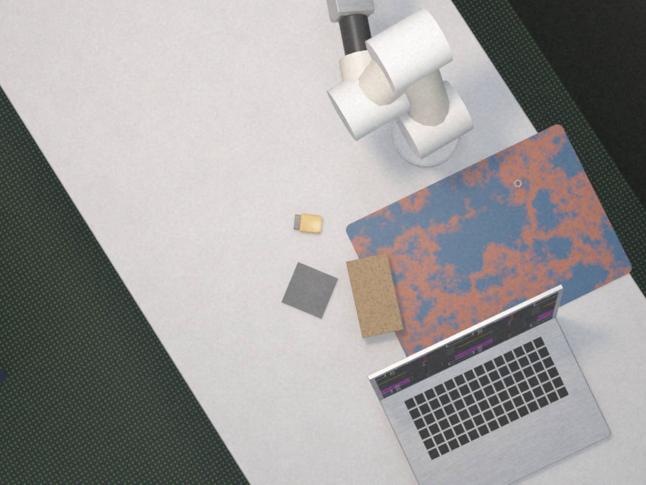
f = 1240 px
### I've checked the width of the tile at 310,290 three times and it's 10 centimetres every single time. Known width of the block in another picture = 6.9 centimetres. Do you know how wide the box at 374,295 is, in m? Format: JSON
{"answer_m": 0.09}

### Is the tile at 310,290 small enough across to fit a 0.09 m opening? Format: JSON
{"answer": false}

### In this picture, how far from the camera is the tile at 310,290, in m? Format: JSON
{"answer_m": 2.83}

